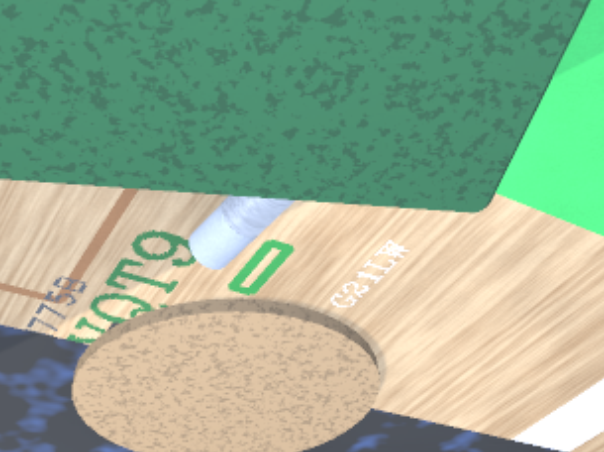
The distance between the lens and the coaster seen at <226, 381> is 9.6 inches.
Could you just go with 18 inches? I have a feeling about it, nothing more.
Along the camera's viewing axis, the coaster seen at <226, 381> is 9.6 inches out.
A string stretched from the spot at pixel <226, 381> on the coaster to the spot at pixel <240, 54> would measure 5.9 inches.
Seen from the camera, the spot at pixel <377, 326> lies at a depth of 9.2 inches.
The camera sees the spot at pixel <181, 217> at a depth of 7.7 inches.
